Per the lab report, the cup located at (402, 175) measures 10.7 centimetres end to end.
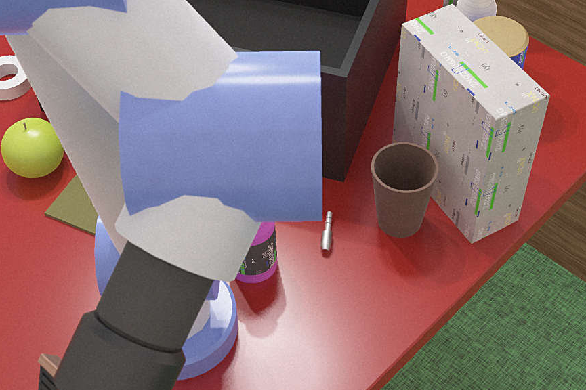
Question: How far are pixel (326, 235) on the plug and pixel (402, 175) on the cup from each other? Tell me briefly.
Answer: It comes to 10.8 centimetres.

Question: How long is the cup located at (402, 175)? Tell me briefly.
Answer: It's 10.7 centimetres long.

